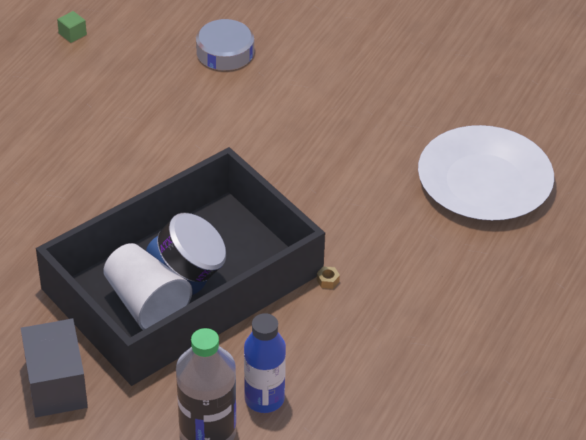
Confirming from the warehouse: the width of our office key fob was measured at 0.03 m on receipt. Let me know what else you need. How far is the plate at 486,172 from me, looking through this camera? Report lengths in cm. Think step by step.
Actual size ≈ 18.4 cm
Edges: (419, 172), (553, 172)
Size in pixels = 553 − 419 = 134 px
Focal length ≈ 1610 px
Distance from the camera = focal length × actual size ÷ size in pixels = 1610 × 18.4 ÷ 134 = 221.1 cm
